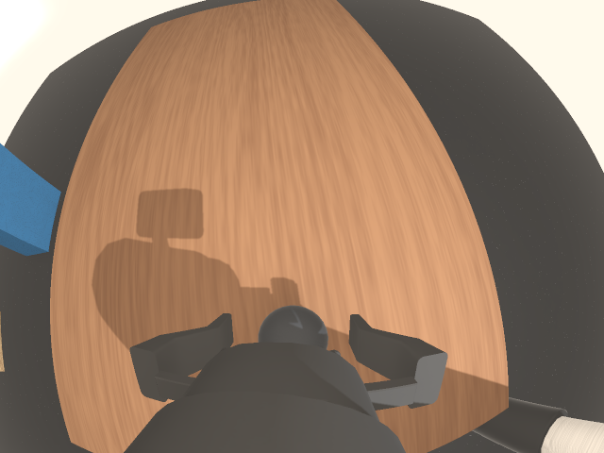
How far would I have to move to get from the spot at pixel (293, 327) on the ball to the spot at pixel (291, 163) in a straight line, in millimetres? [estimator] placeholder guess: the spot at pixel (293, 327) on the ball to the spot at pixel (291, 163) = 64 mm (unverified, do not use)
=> 184 mm
